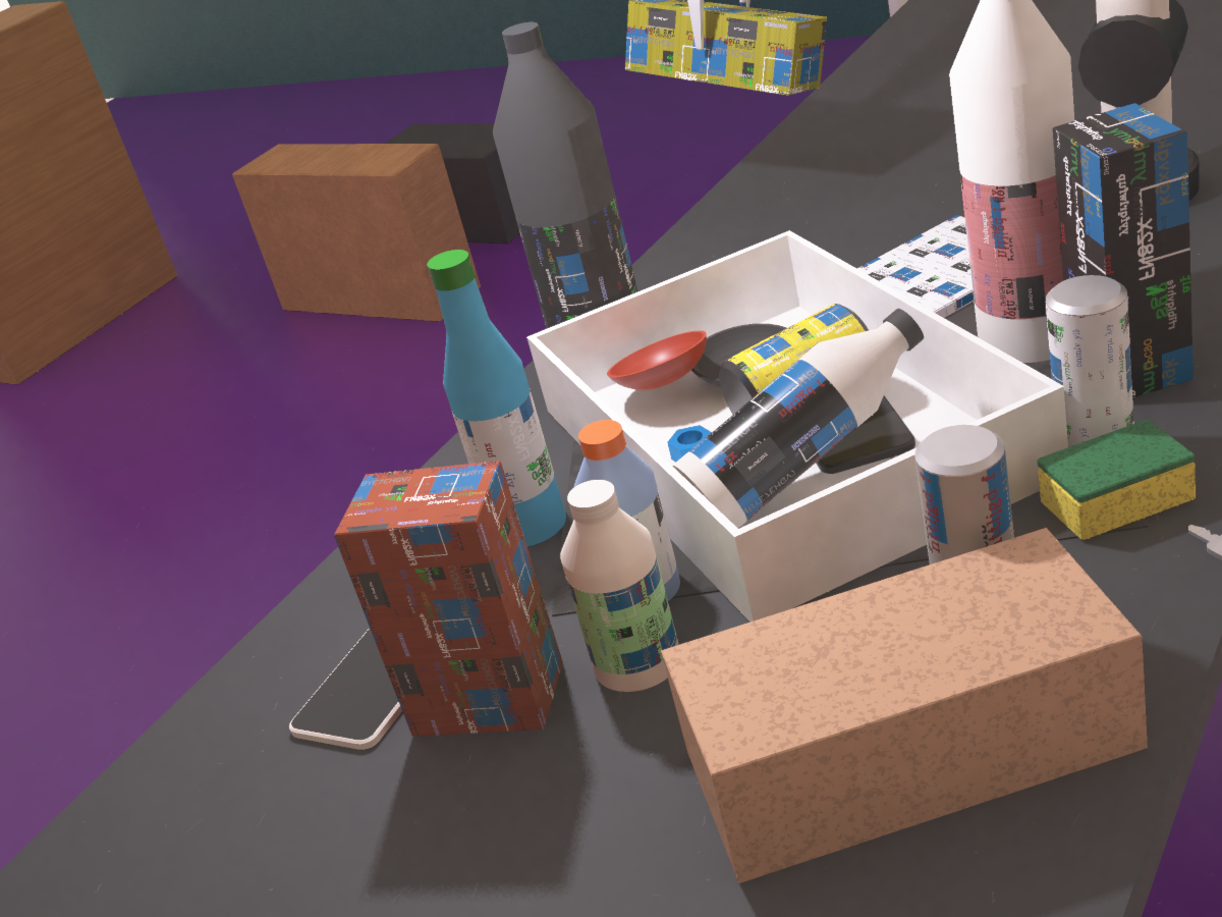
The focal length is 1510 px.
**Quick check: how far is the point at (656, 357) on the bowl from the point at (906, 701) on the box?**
56cm.

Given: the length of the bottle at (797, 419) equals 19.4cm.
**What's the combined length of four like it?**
77.6cm.

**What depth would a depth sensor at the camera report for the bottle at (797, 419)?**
102.4cm.

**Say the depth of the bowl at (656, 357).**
124.9cm.

